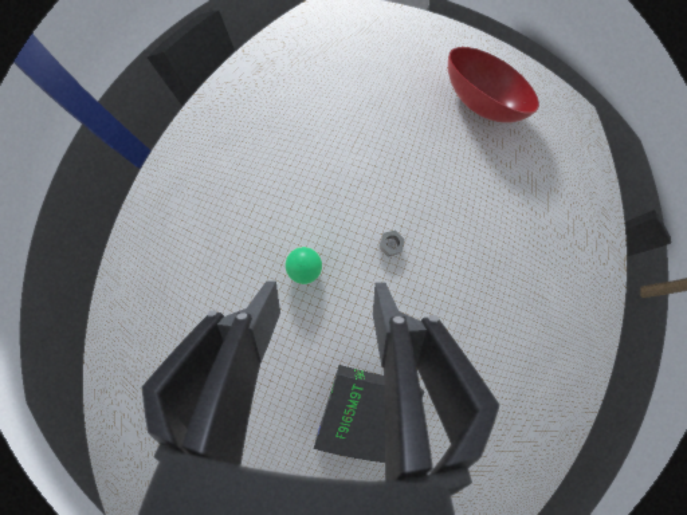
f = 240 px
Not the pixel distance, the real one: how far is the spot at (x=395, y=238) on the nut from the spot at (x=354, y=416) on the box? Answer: Around 20.1 centimeters
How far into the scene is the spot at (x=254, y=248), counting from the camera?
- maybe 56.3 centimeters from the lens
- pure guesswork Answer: Around 27.7 centimeters
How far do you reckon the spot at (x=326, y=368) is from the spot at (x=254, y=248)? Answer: Around 16.5 centimeters
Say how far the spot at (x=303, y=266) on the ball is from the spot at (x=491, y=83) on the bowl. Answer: Around 48.4 centimeters
